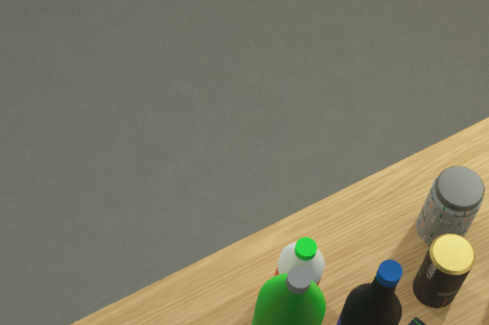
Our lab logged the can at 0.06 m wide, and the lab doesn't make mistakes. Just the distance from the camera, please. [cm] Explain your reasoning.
Physical span = 6.0 cm (as stated)
Endpoints: (423, 260), (463, 280)
Span in pixels = √((463 - 423)² + (280 - 260)²) = 45 px
Focal length ≈ 1220 px
Distance = focal length · physical span / span in pixels = 1220 · 6.0 / 45 = 162.7 cm
